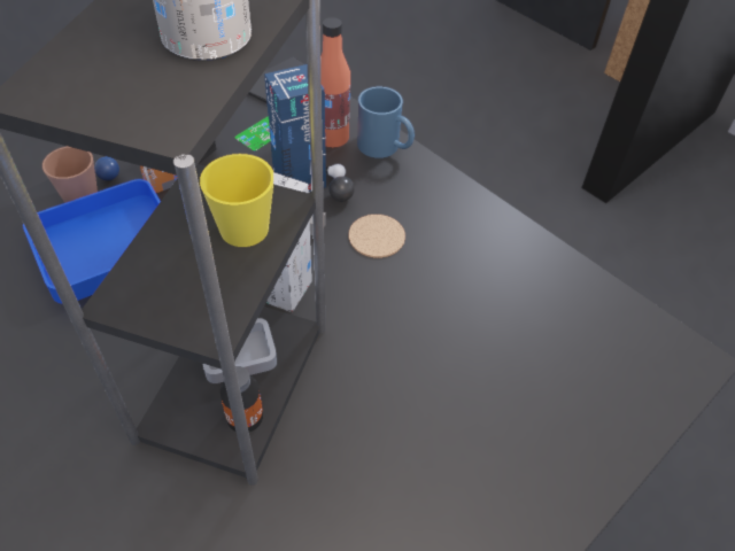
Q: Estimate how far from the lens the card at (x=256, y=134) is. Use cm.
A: 131.9 cm
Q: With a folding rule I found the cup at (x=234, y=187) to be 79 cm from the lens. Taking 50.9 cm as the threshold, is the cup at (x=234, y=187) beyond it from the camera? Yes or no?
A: Yes
